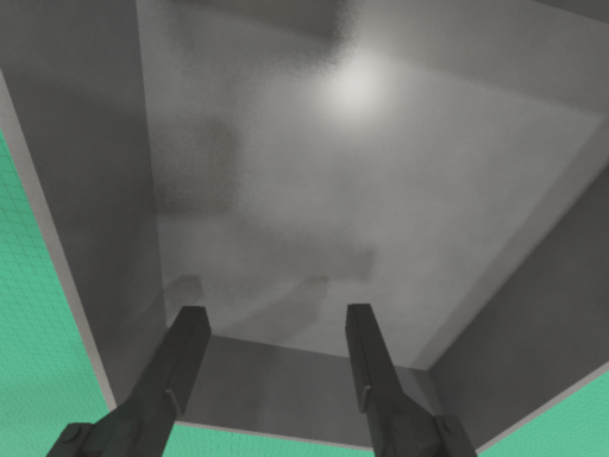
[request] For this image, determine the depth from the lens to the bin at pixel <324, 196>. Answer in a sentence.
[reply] The camera is separated from the bin at pixel <324, 196> by 13.2 cm.
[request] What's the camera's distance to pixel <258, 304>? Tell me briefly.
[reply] The camera sees pixel <258, 304> at a depth of 17.5 cm.
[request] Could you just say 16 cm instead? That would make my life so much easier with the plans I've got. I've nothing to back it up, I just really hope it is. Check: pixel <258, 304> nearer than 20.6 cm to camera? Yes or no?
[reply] Yes
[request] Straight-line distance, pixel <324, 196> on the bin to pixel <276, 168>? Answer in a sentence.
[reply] In the real scene, pixel <324, 196> on the bin and pixel <276, 168> are separated by 2.7 cm, point to point.
